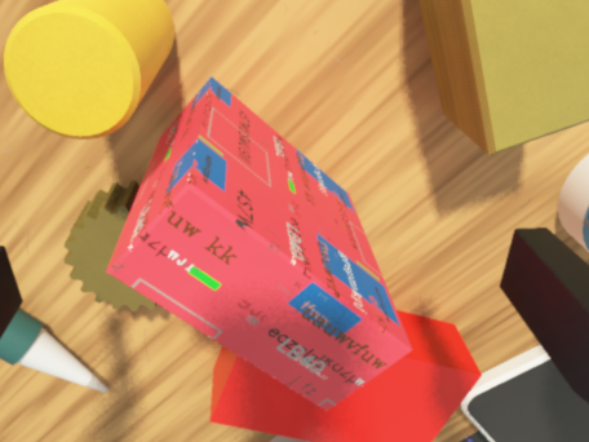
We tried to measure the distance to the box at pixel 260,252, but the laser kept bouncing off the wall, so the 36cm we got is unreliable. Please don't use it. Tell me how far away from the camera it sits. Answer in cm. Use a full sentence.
Measured from the camera, the box at pixel 260,252 is 9.5 centimetres away.
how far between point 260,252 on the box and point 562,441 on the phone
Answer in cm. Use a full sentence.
Taking depth into account, point 260,252 on the box and point 562,441 on the phone are 22 centimetres apart.
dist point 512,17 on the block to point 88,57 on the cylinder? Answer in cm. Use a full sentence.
The straight-line distance between point 512,17 on the block and point 88,57 on the cylinder is 9.3 centimetres.
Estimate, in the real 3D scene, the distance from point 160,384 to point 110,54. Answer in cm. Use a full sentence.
The 3D distance between point 160,384 and point 110,54 comes to 16.6 centimetres.
